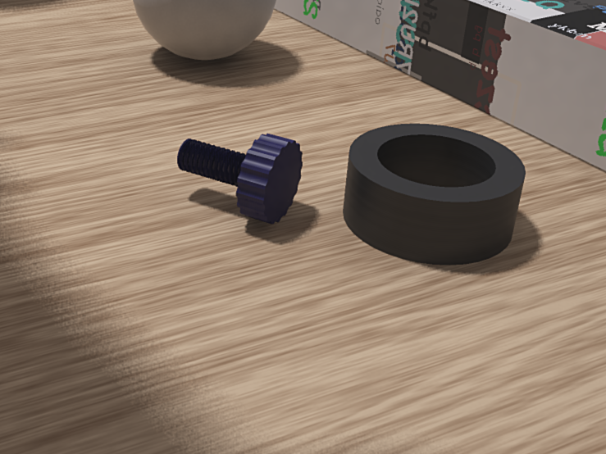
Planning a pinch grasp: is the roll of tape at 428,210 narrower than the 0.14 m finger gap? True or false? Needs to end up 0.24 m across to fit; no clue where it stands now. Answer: True.
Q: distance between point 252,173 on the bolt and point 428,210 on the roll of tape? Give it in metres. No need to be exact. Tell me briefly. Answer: approx 0.05 m
